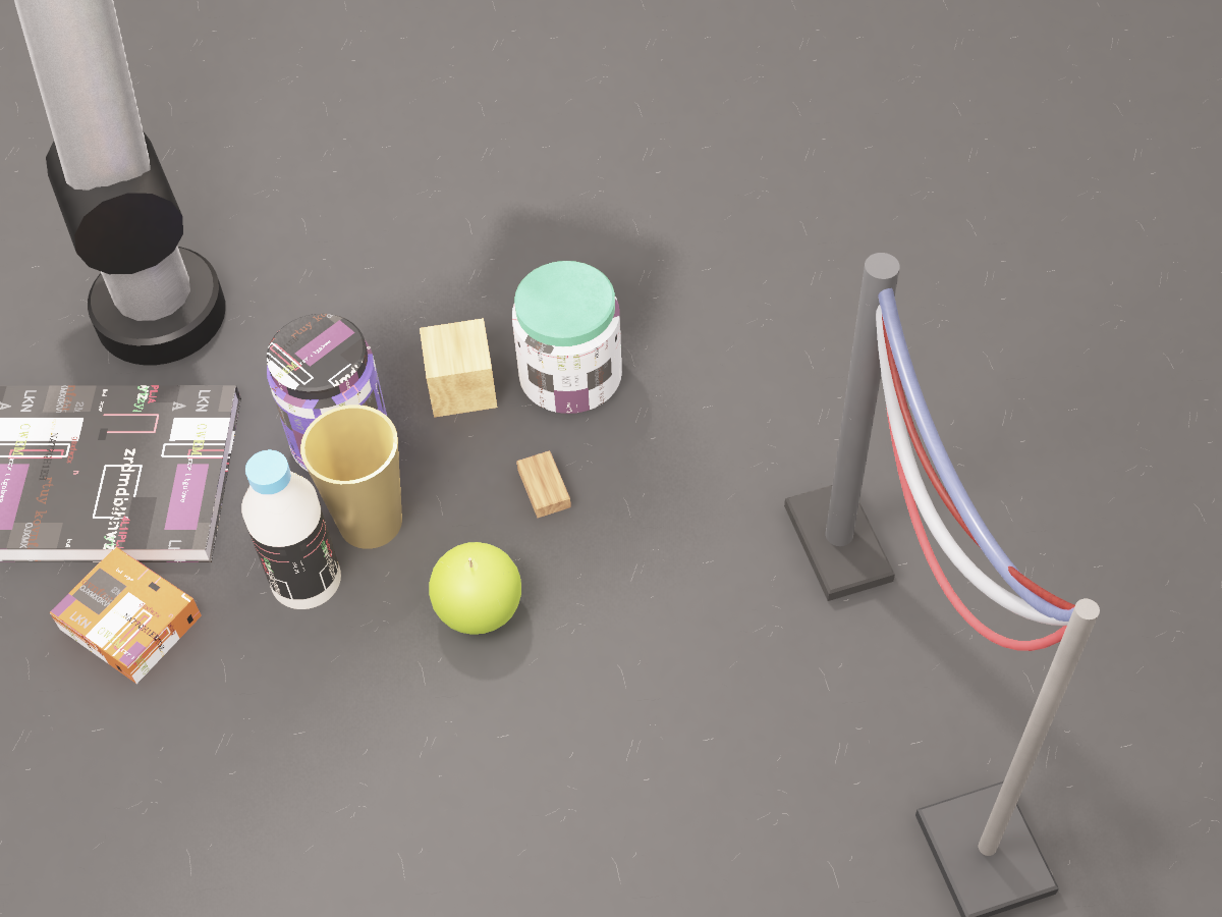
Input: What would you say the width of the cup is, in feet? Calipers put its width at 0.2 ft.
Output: 0.2 ft
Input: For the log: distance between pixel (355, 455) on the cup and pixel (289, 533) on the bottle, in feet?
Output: 0.4 ft
